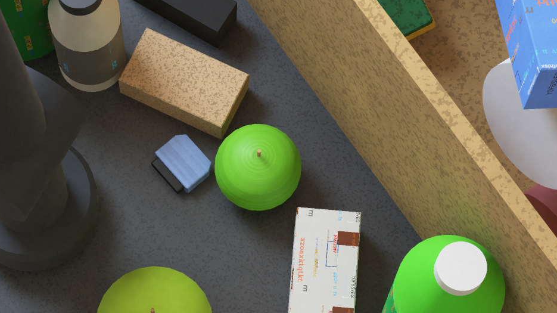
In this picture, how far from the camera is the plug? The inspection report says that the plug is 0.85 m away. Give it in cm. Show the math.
Depth ≈ 85.0 cm (your figure)
There's nothing to calculate: the depth is 85.0 cm.
